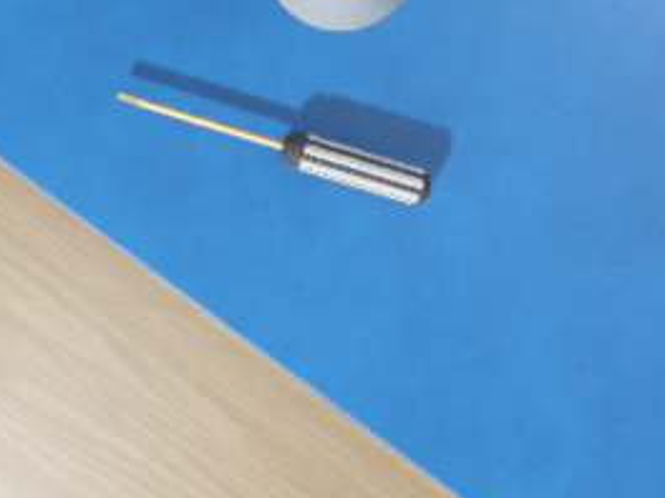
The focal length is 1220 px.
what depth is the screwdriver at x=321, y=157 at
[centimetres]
The screwdriver at x=321, y=157 has a depth from the camera of 56.3 centimeters.
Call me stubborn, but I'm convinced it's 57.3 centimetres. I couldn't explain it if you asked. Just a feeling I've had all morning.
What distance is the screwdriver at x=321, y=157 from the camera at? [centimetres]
The depth of the screwdriver at x=321, y=157 is 56.3 centimeters.
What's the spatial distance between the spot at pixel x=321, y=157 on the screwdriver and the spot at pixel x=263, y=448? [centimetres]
The straight-line distance between the spot at pixel x=321, y=157 on the screwdriver and the spot at pixel x=263, y=448 is 94.1 centimeters.
